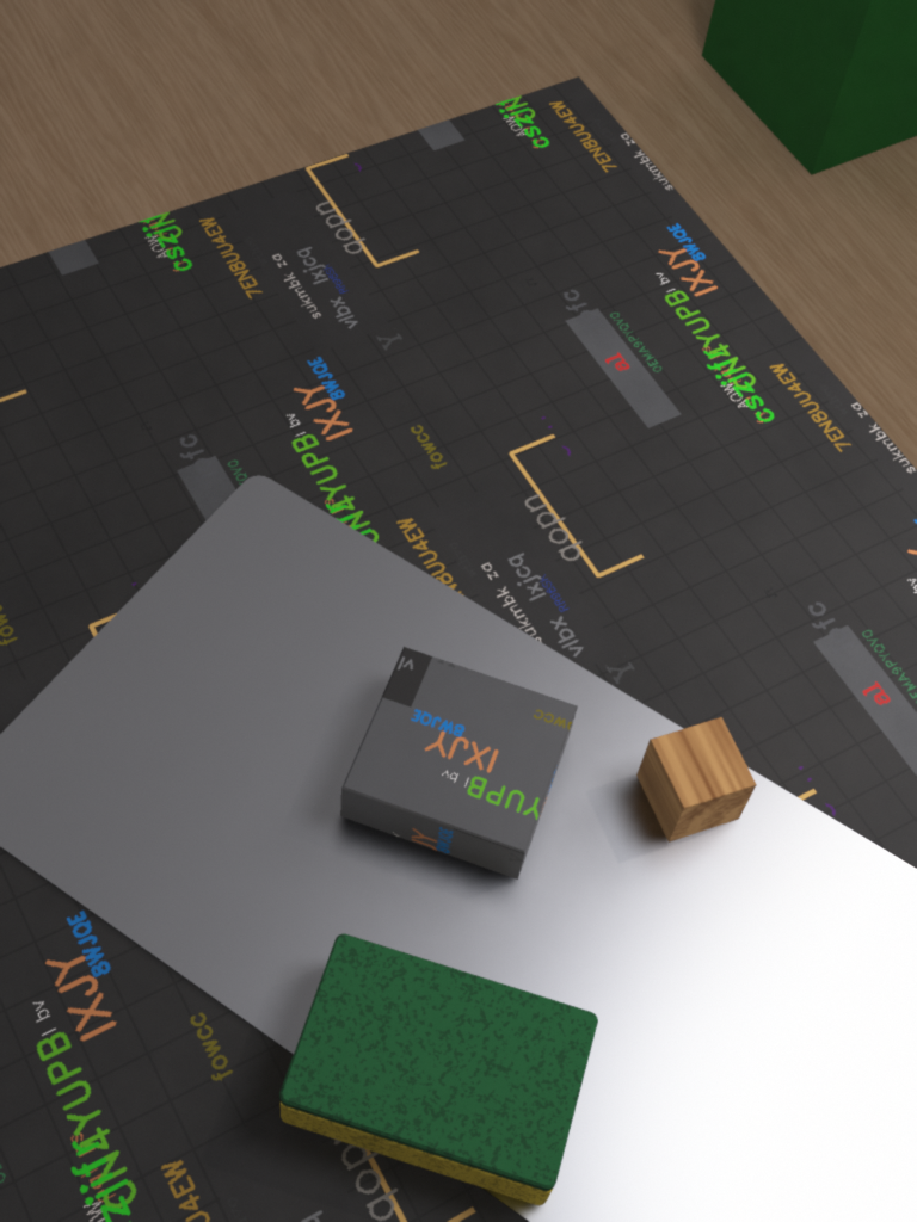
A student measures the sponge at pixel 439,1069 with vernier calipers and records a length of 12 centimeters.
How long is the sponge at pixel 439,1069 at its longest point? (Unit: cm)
12cm
